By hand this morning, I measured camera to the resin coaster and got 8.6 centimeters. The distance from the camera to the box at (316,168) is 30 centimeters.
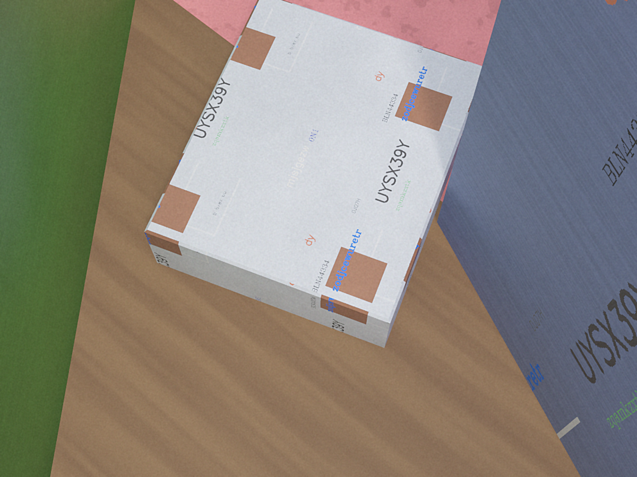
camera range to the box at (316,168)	30 centimeters
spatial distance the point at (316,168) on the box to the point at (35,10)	9.3 centimeters
